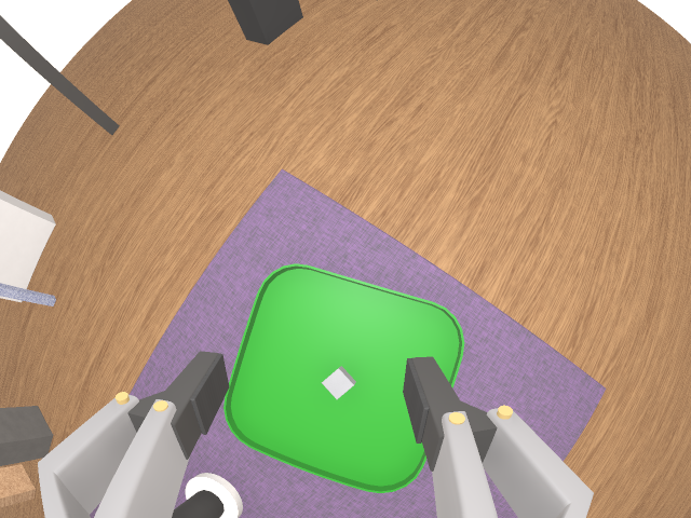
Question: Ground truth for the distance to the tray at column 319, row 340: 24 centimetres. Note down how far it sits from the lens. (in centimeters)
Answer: 24 centimetres

